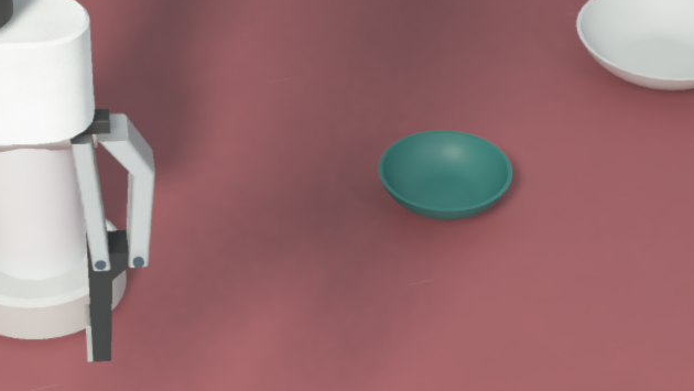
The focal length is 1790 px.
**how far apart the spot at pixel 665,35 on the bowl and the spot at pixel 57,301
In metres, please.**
Roughly 0.574 meters.

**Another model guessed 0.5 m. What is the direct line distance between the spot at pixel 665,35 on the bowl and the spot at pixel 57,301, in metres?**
Roughly 0.574 meters.

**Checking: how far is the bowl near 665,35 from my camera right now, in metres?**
Roughly 1.454 meters.

